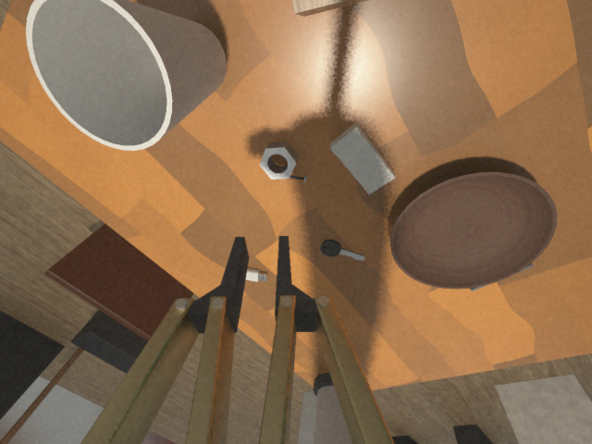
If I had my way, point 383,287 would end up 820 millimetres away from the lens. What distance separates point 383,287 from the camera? Estimated at 362 millimetres.
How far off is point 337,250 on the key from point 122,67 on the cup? Looks like 266 millimetres.
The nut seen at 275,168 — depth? 276 millimetres, roughly.
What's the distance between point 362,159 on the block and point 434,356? Just about 365 millimetres.
